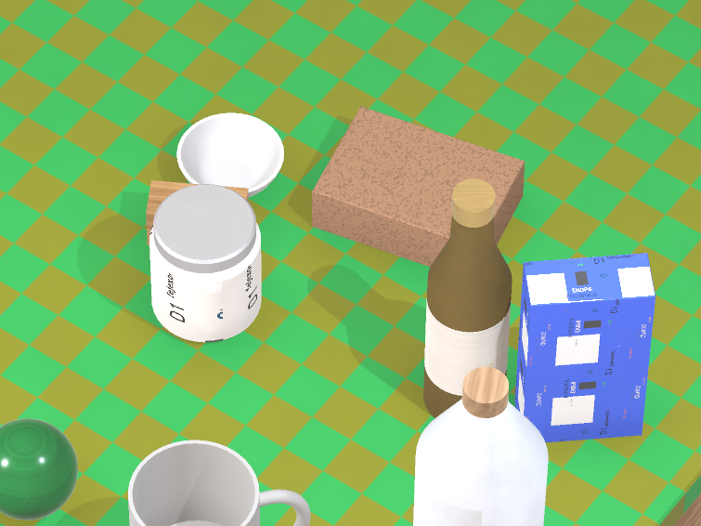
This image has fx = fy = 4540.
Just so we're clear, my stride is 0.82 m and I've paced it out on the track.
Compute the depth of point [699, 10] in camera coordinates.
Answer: ~3.57 m
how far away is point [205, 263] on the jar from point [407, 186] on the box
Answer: ~0.2 m
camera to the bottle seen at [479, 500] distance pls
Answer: ~2.98 m
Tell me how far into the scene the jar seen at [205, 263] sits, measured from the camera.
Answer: ~3.29 m
